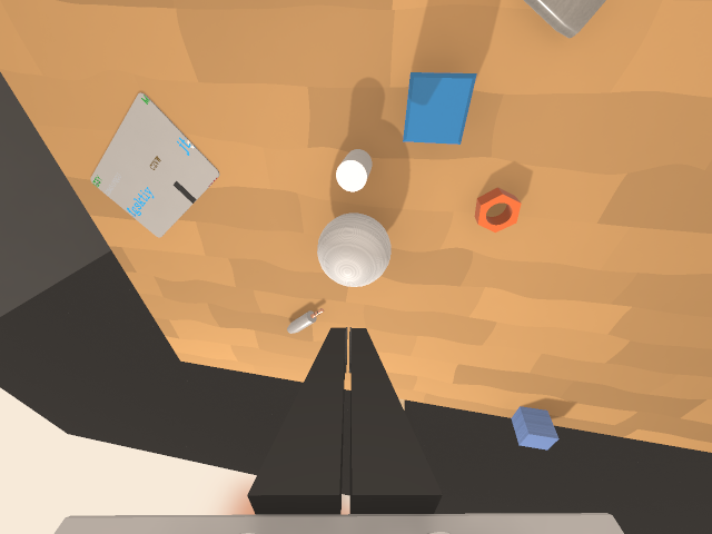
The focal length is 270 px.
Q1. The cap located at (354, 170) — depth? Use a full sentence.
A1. The distance between the lens and the cap located at (354, 170) is 0.128 meters.

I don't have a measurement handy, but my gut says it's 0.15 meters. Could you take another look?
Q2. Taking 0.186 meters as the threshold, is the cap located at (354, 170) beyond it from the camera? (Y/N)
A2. N

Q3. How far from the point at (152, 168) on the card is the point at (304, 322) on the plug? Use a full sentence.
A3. The distance from the point at (304, 322) on the plug to the point at (152, 168) on the card is 0.147 meters.

